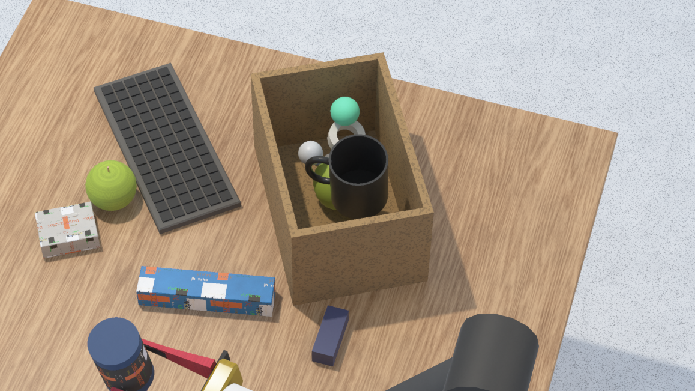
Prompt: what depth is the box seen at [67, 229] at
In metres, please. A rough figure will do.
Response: 2.5m.

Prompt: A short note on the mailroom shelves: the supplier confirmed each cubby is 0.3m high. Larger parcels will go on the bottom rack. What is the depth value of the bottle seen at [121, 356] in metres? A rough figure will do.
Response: 2m.

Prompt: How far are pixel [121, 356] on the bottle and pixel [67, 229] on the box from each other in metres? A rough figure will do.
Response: 0.5m.

